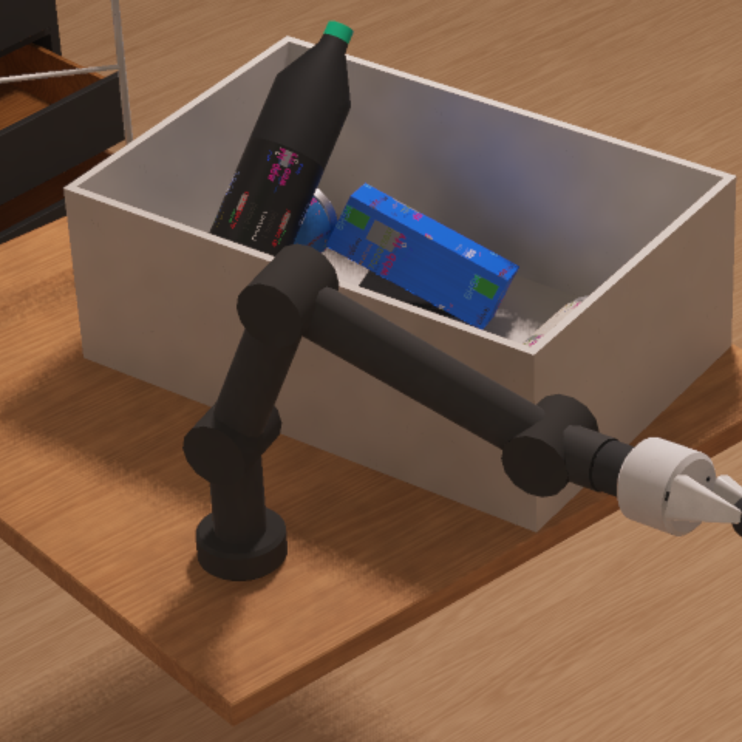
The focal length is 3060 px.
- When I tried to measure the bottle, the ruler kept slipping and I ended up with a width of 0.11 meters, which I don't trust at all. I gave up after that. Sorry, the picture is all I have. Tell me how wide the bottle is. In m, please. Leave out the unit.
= 0.09
